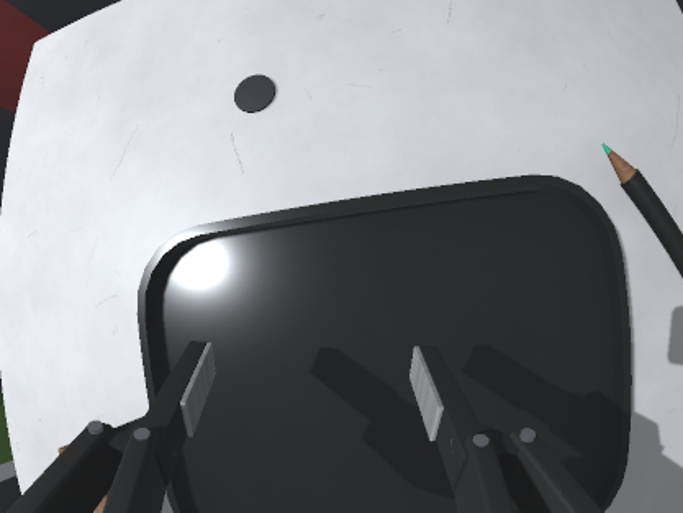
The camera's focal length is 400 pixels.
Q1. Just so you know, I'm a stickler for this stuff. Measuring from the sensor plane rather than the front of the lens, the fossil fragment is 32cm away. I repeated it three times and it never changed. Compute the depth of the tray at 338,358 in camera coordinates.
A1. 19.4cm

